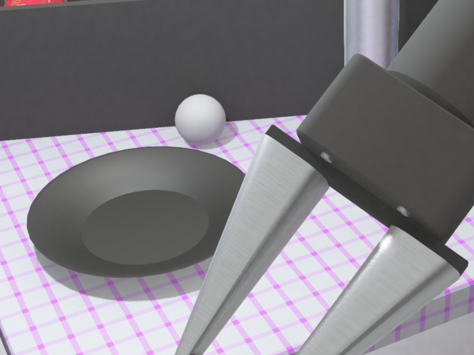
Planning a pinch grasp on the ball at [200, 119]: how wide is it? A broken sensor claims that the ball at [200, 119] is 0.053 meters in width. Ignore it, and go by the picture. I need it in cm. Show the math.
Distance ≈ 84.5 cm
Edges: (175, 119), (225, 119)
Span in pixels = 225 - 175 = 50 px
Focal length ≈ 1010 px
True span = distance * span in pixels / focal length = 84.5 * 50 / 1010 = 4.2 cm
